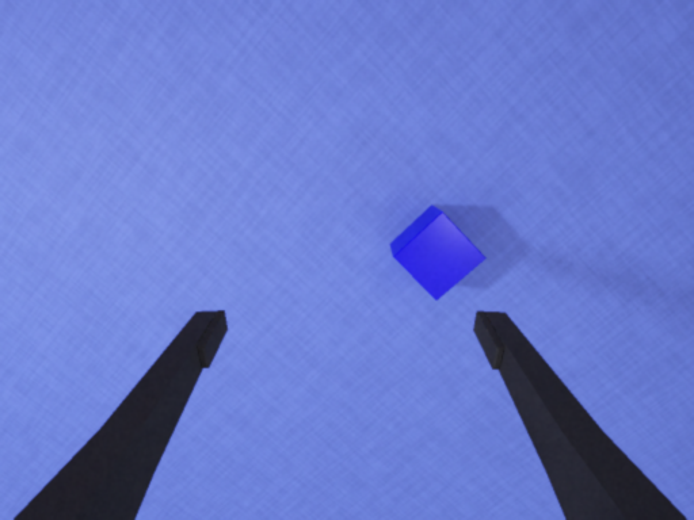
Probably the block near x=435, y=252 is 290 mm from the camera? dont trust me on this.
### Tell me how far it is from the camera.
214 mm

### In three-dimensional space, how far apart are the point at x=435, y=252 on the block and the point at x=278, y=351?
140 mm

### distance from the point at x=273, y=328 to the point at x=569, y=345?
212 mm

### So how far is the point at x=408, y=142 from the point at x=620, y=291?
175 mm

